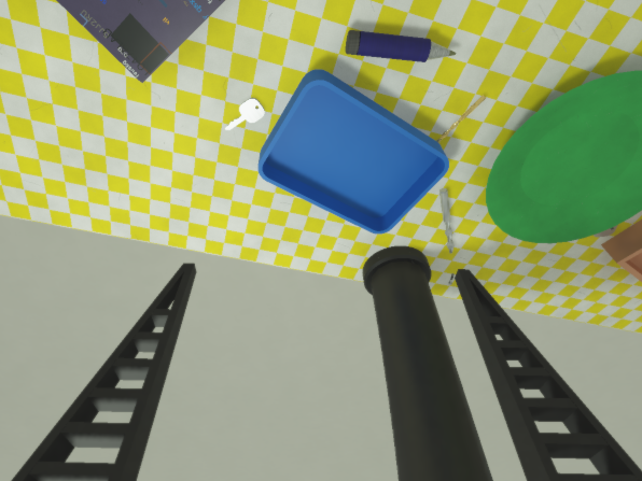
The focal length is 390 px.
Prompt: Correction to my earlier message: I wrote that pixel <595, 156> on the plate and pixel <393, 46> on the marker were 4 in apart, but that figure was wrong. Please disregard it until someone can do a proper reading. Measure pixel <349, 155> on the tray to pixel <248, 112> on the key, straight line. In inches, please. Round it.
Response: around 4 in

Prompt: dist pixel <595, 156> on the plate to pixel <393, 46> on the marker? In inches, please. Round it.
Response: around 10 in

